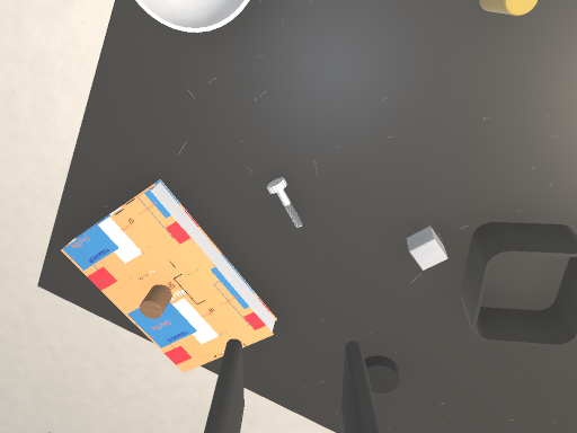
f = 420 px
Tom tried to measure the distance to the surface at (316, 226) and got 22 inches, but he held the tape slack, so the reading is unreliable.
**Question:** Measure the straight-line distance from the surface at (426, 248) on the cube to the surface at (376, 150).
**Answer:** That's roughly 4.1 inches.

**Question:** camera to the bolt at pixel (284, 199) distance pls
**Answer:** 16.1 inches or so.

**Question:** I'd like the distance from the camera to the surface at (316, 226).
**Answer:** Roughly 17 inches.

